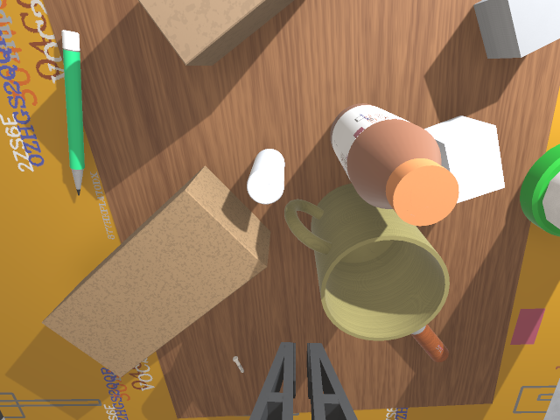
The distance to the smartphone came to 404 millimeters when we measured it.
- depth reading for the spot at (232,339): 396 millimeters.
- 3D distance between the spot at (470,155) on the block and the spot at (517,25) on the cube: 88 millimeters.
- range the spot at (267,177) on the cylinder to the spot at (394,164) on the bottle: 101 millimeters.
